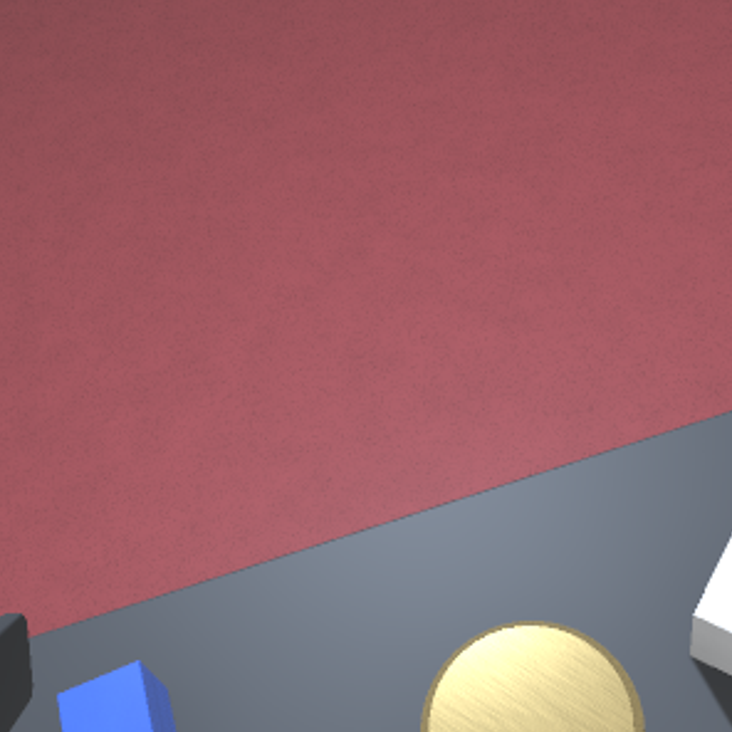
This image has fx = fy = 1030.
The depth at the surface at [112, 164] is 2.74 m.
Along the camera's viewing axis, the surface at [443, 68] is 2.7 m out.
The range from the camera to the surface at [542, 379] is 2.03 m.
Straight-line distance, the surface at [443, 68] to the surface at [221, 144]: 0.62 m.
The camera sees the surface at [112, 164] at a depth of 2.74 m.
